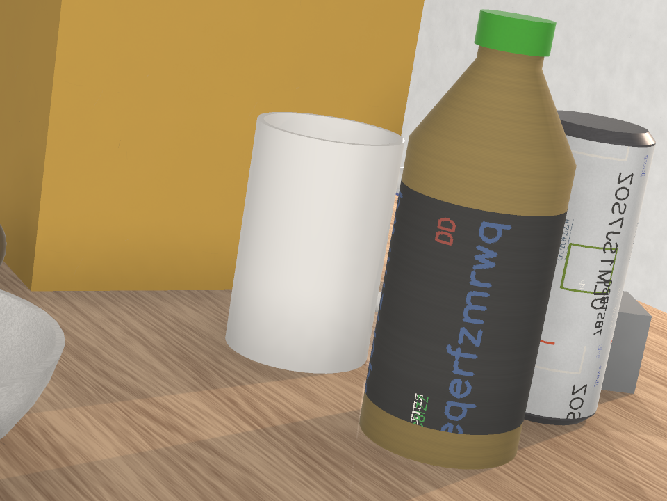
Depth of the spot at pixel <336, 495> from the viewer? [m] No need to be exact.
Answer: 0.5 metres.
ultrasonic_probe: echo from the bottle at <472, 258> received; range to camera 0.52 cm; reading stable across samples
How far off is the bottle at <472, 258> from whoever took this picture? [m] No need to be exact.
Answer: I think there's been a mix-up: it looks like 0.52 metres, not 0.52 cm.
